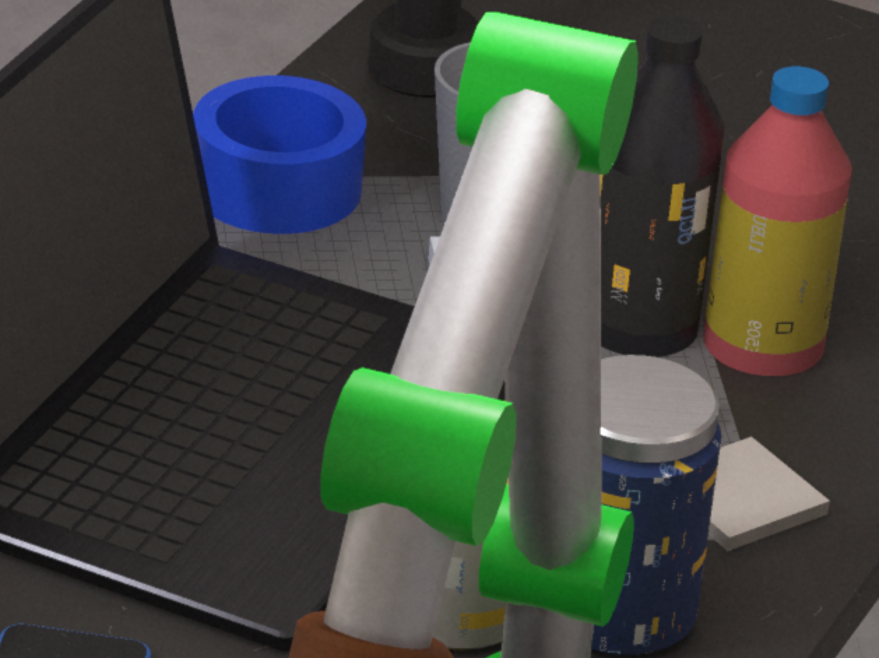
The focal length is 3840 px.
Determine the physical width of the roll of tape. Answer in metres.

Roughly 0.09 metres.

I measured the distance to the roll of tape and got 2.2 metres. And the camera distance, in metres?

It's 2.2 metres away.

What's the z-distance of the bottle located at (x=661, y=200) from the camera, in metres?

2.07 metres.

